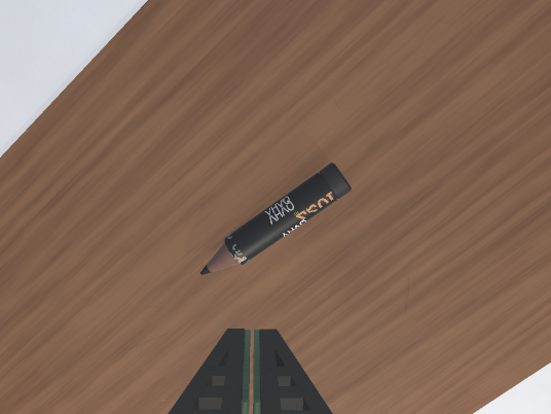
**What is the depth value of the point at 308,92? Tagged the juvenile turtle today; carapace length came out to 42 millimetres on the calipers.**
About 216 millimetres

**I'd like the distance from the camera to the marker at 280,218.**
About 214 millimetres

